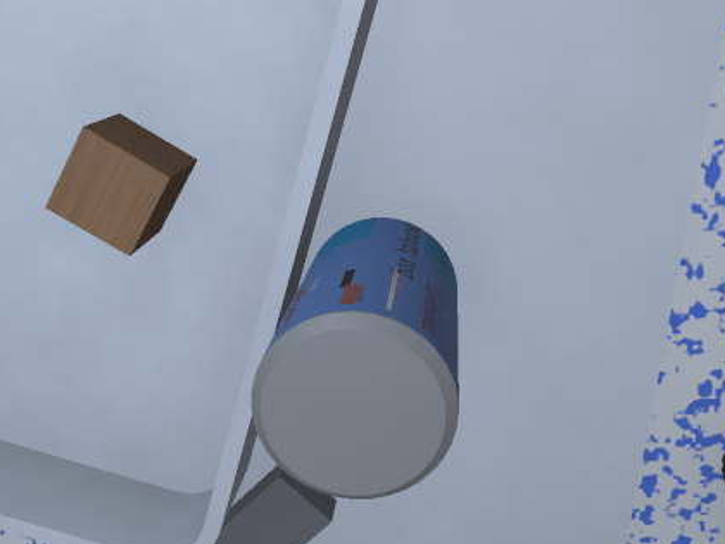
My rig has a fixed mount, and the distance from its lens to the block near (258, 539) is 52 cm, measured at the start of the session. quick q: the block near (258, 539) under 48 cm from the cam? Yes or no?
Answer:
no
